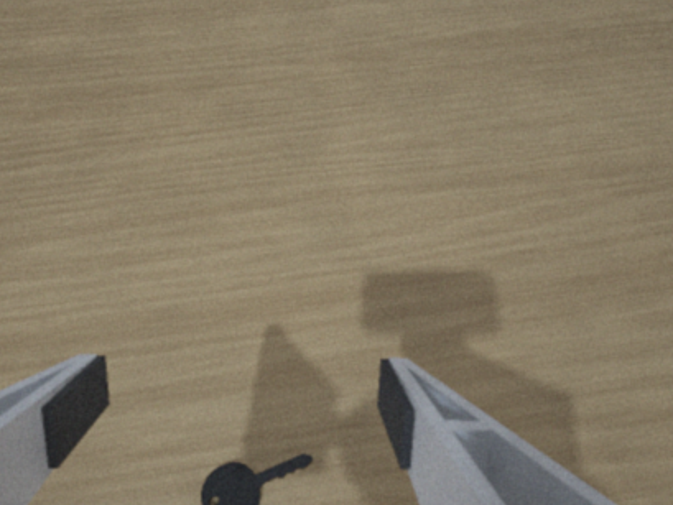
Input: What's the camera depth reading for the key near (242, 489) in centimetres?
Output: Estimated at 16.7 centimetres.
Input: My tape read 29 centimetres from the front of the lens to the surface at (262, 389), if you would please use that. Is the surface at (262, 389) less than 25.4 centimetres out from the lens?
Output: nope
